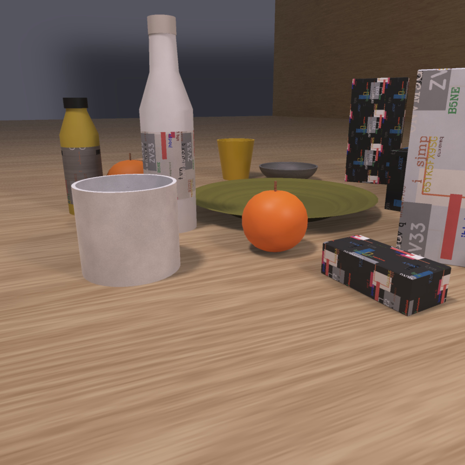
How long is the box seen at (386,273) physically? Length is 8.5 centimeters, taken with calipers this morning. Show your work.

True span = 8.5 cm (as stated)
Answer: 8.5 cm
